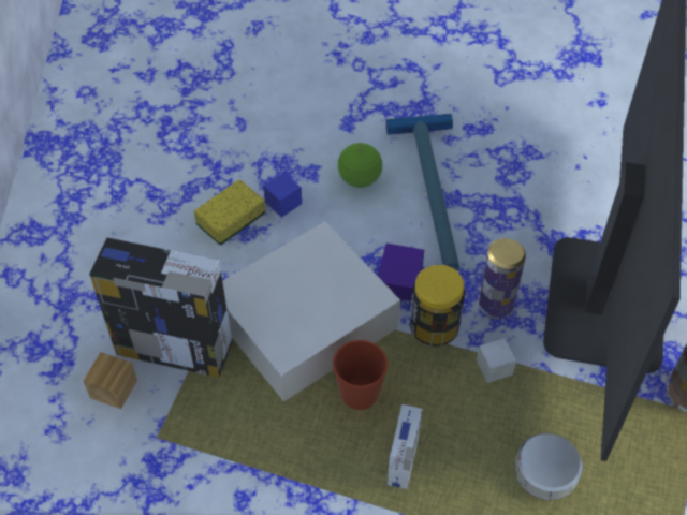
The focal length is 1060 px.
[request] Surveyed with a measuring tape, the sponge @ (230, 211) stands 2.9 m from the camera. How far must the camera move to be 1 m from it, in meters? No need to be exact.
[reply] 1.9 m
